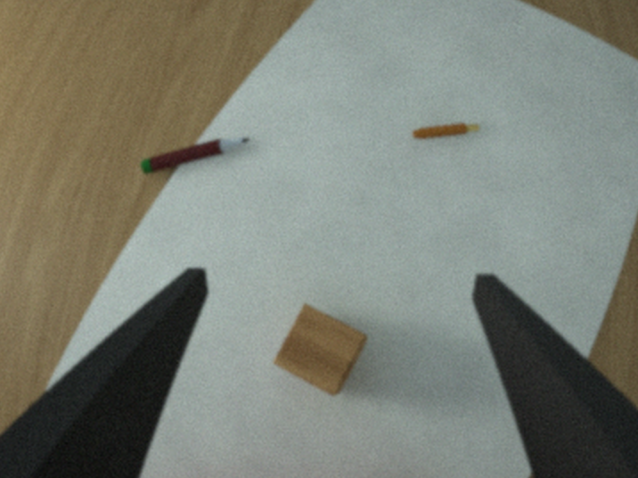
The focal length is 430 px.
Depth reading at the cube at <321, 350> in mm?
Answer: 238 mm
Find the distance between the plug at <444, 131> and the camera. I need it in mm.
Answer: 304 mm
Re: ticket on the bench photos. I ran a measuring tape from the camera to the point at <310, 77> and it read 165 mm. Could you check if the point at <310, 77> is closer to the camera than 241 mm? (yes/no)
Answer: yes
